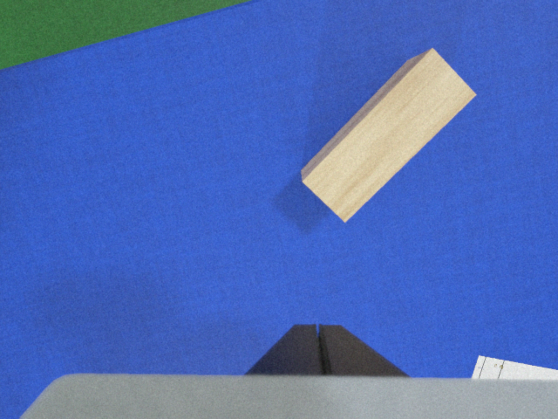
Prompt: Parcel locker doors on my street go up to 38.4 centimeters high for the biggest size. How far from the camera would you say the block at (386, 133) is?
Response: Its depth is about 18.1 centimeters.

